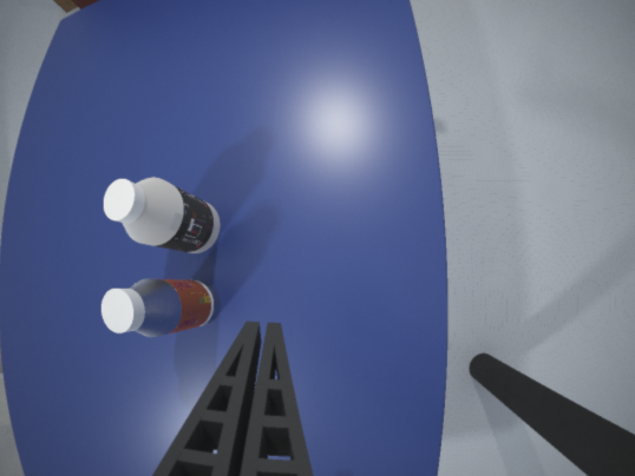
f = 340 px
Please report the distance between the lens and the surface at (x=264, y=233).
approximately 31.6 centimetres

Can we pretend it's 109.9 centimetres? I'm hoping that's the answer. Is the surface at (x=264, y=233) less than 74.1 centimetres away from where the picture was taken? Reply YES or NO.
YES

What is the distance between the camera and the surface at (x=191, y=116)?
approximately 34.6 centimetres

